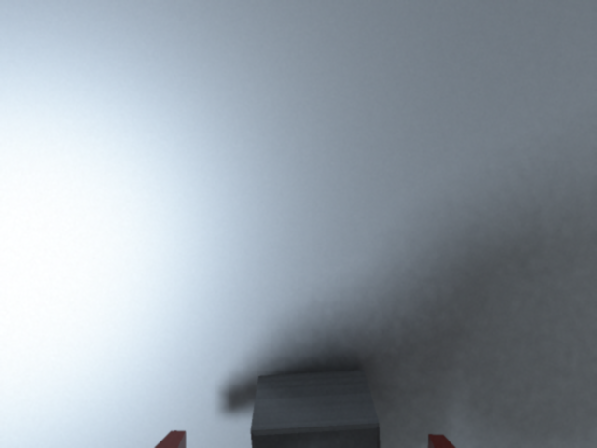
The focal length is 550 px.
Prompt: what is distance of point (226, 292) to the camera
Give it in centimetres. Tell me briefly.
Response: The camera is 17.3 centimeters from point (226, 292).

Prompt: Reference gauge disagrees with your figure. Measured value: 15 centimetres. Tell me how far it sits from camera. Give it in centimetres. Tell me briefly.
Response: 15 centimeters from the camera.

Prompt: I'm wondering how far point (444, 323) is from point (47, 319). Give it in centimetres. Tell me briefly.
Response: 11 centimeters

